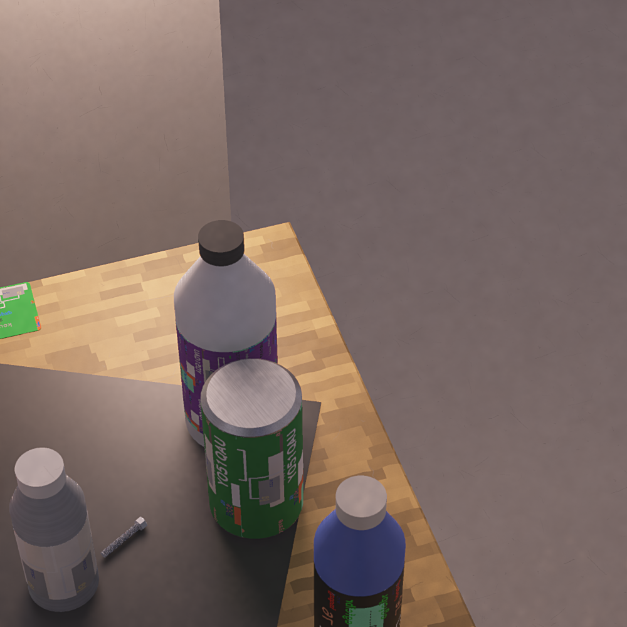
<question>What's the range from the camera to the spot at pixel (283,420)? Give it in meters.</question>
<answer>About 1.014 meters.</answer>
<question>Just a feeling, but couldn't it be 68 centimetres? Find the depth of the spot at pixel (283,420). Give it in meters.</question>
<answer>About 1.014 meters.</answer>
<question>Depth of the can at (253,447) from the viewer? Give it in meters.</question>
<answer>About 1.016 meters.</answer>
